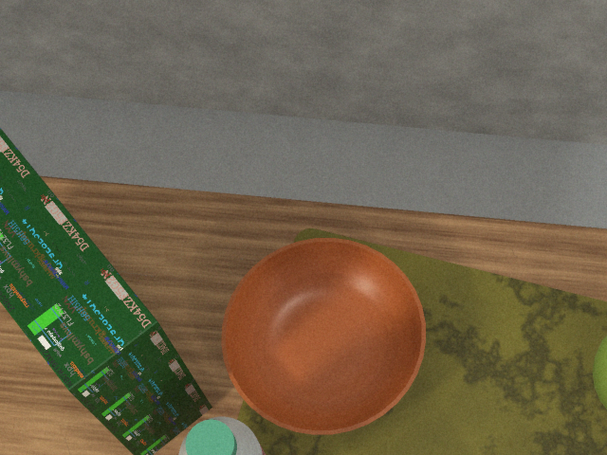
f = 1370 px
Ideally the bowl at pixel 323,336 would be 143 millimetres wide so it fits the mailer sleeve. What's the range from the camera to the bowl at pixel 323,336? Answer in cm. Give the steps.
True span ≈ 14.4 cm
Edges: (222, 336), (425, 336)
Apparent span = 425 − 222 = 203 px
Depth = focal length × true span / apparent span = 1370 × 14.4 / 203 = 97.2 cm
